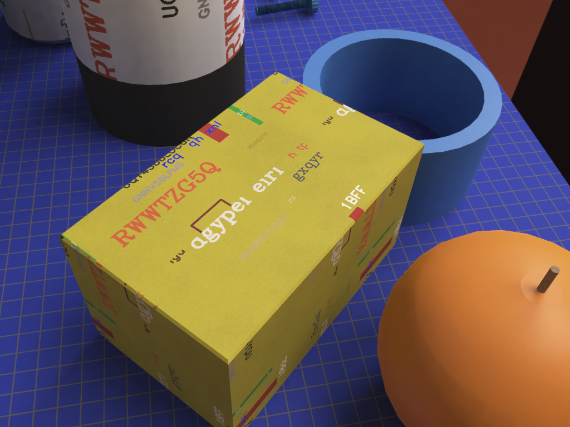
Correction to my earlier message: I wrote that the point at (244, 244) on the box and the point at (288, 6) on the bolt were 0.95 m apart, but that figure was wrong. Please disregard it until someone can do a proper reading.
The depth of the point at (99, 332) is 0.232 m.
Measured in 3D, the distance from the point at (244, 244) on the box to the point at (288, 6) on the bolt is 0.248 m.
